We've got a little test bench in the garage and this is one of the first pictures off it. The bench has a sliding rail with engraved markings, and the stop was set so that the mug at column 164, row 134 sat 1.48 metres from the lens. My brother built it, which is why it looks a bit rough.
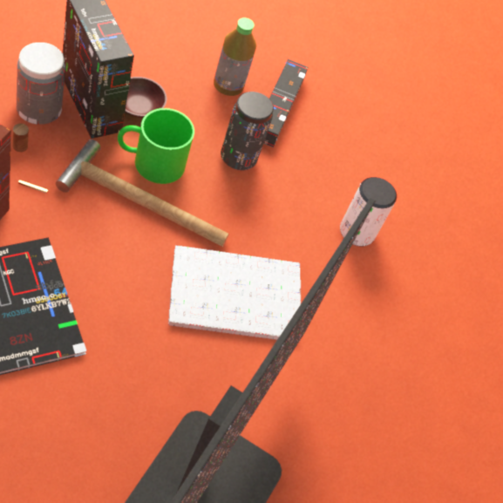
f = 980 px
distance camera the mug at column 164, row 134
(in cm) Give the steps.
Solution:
Depth = 148.0 cm (from the question)
So the depth is 148.0 cm.
